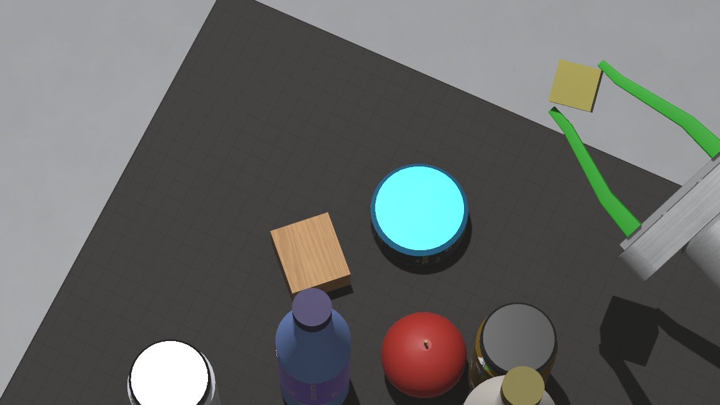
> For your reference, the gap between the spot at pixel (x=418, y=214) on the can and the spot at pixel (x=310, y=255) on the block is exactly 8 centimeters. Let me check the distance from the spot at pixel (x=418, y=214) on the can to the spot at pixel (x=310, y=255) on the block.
8 centimeters
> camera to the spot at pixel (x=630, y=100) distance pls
about 220 centimeters
